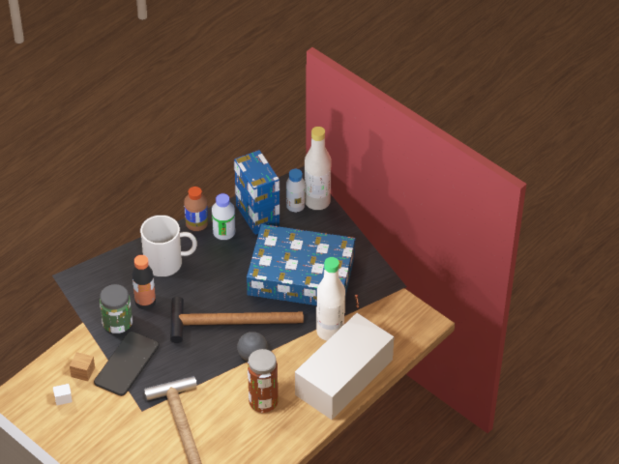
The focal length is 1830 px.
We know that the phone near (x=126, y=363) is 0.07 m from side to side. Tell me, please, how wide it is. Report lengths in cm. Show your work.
Physical span ≈ 7.0 cm (from the question)
Answer: 7.0 cm
